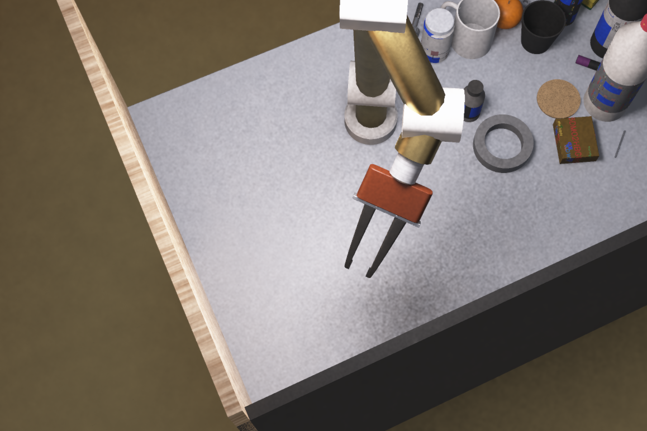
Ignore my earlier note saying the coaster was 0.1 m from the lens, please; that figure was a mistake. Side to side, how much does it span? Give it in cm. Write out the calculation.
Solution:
Depth: about 188.5 cm
Edges: (537, 99), (580, 99)
Size in pixels = 580 - 537 = 43 px
Focal length: about 940 px
Physical size = depth * size in pixels / focal length = 188.5 * 43 / 940 = 8.6 cm
